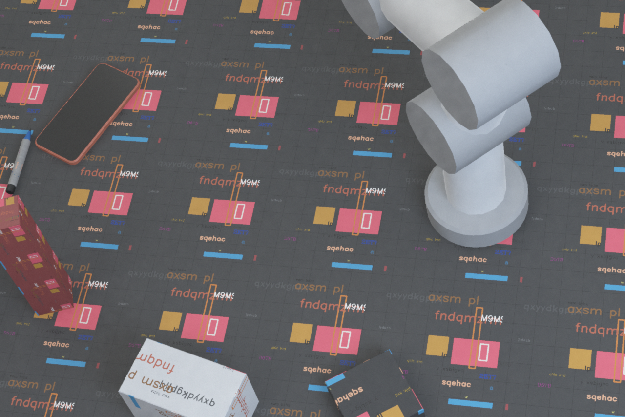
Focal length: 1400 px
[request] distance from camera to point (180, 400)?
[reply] Roughly 1.47 m.
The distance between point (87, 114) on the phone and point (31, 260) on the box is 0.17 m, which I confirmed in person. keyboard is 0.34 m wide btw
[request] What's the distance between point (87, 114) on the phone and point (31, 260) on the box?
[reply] 0.17 m.
